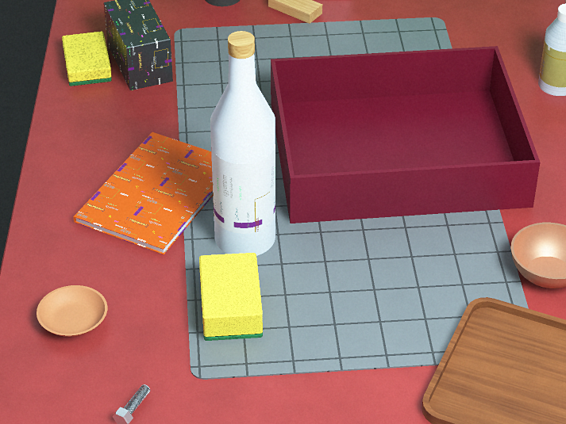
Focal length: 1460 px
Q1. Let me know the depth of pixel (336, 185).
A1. 1.81 metres

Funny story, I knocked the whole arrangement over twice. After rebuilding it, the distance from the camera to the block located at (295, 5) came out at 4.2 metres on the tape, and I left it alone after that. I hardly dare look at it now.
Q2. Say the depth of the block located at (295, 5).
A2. 4.2 metres

